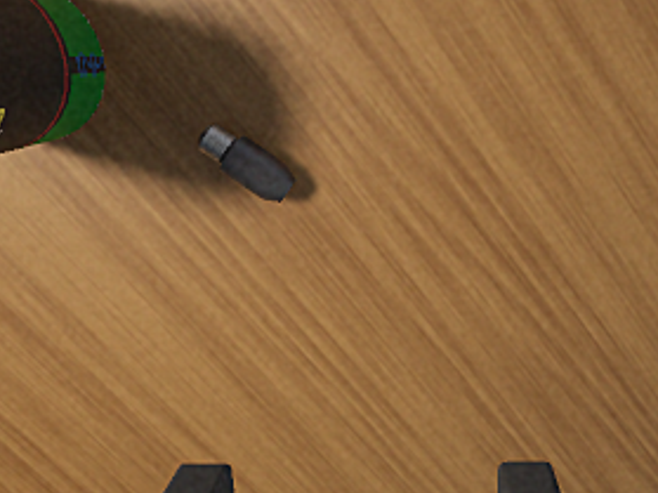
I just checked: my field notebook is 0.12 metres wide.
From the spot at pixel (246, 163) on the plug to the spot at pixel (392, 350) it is 0.12 metres.
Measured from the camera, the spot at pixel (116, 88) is 0.28 metres away.
